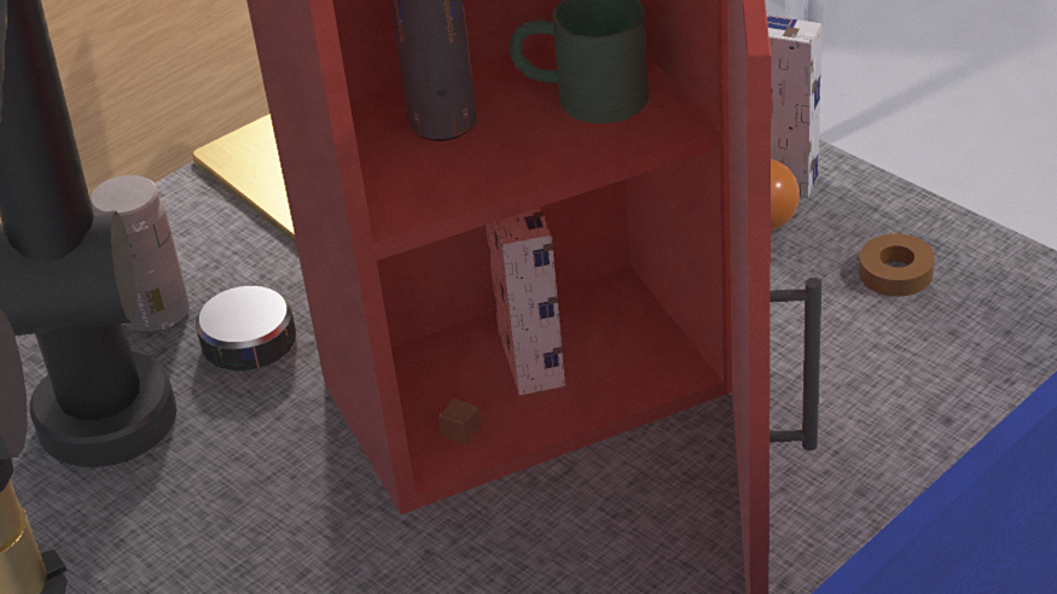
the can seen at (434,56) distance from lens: 4.9 feet
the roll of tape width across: 0.2 feet
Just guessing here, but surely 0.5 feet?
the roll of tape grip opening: 0.2 feet
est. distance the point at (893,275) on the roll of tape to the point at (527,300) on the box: 1.2 feet
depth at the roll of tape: 6 feet
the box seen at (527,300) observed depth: 5.4 feet
